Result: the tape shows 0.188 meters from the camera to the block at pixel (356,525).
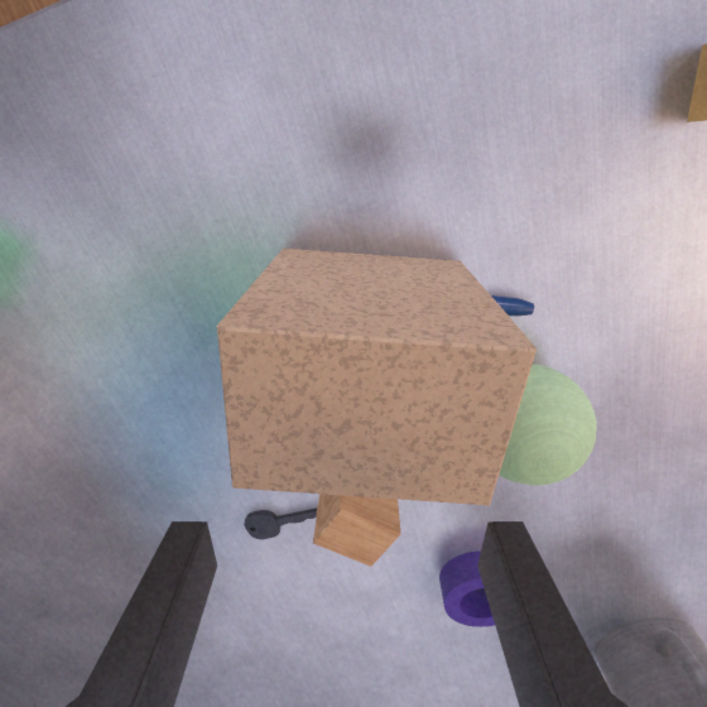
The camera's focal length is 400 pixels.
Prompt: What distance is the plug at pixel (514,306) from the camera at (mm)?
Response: 169 mm.

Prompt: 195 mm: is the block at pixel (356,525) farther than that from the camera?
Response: Nope.

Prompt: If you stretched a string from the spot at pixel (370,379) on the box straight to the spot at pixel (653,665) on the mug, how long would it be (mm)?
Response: 306 mm.

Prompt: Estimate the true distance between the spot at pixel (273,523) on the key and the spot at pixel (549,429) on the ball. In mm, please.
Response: 165 mm.

